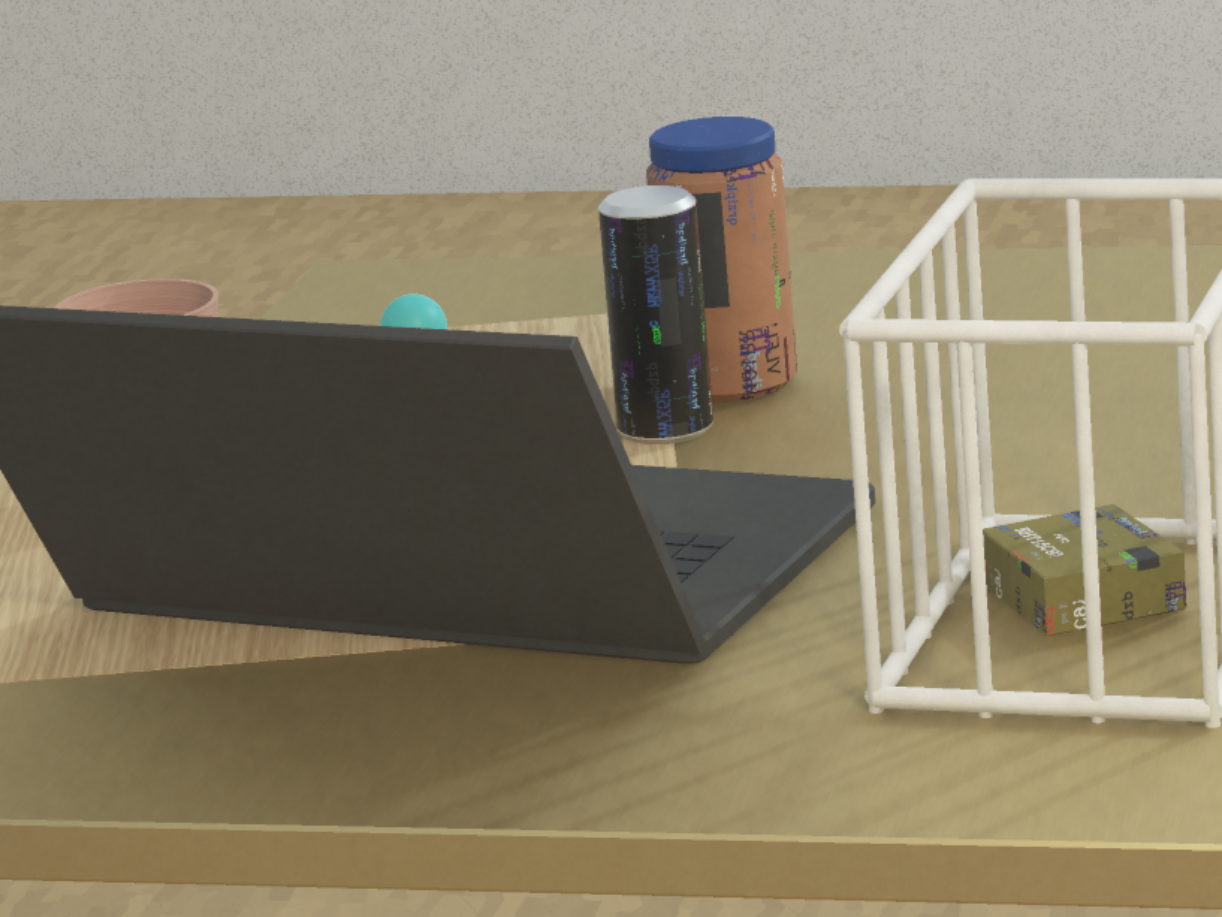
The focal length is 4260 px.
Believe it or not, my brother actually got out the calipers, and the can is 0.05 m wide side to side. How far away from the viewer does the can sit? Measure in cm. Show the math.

Actual span ≈ 5.0 cm, as given
Edges: (607, 319), (703, 311)
Span in pixels = √((703 − 607)² + (319 − 311)²) = 96 px
Depth = focal length × actual span / span in pixels = 4260 × 5.0 / 96 = 221.9 cm
